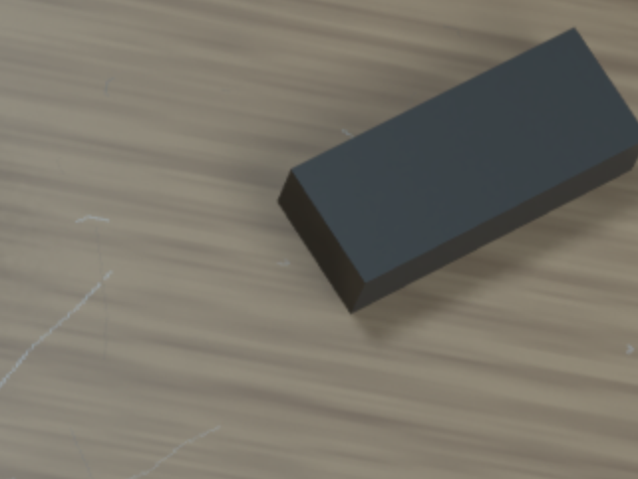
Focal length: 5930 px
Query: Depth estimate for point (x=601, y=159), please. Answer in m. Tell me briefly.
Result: The camera sees point (x=601, y=159) at a depth of 1.8 metres.
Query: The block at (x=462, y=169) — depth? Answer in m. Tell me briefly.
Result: The block at (x=462, y=169) has a depth from the camera of 1.79 metres.
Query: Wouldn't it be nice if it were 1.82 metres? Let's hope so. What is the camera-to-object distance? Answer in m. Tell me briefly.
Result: The camera sees the block at (x=462, y=169) at a depth of 1.79 metres.
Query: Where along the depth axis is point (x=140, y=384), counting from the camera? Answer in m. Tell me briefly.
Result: The range from the camera to point (x=140, y=384) is 1.77 metres.
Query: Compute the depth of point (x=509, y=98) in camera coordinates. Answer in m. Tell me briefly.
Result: Point (x=509, y=98) is at a depth of 1.8 metres.
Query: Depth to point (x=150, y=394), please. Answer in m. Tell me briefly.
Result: Along the camera's viewing axis, point (x=150, y=394) is 1.77 metres out.
